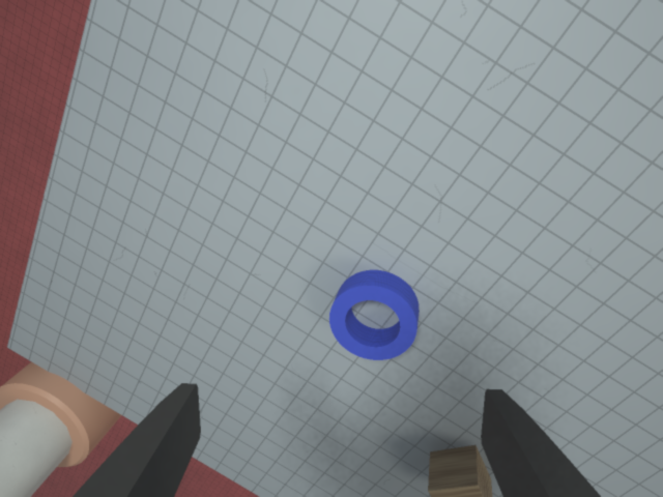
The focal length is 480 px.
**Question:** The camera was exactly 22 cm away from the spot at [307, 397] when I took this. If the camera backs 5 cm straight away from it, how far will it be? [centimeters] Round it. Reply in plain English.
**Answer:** That would be 27 cm.

